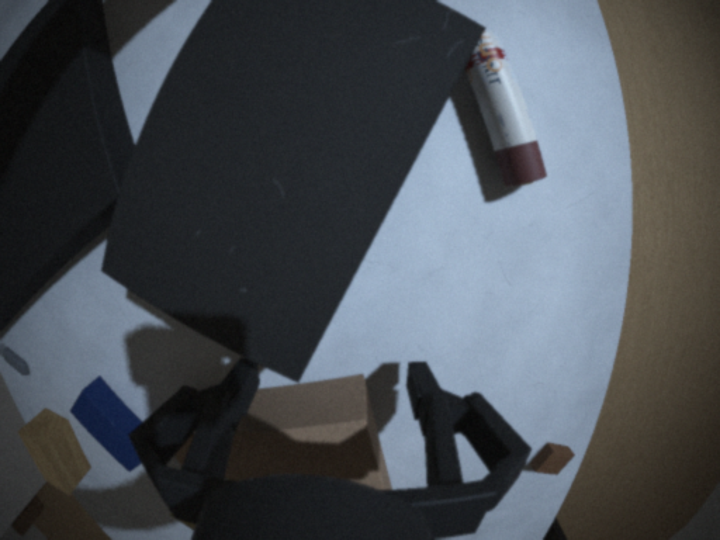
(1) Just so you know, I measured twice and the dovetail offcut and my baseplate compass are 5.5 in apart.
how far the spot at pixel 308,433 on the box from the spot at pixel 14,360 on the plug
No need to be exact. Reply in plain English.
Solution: About 11 in.
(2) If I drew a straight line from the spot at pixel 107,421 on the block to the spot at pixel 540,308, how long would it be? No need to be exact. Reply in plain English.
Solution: My estimate is 11 in.
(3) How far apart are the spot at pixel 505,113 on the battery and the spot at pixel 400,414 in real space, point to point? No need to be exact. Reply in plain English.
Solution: My estimate is 6 in.
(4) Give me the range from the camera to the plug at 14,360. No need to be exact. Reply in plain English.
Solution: It's 6 in away.
